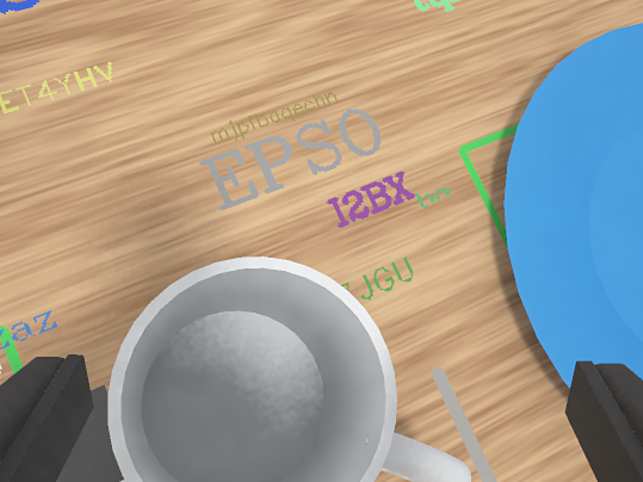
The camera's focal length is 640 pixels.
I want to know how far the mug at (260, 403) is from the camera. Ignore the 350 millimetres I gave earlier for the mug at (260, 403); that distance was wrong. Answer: approximately 232 millimetres
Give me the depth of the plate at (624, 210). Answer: approximately 284 millimetres
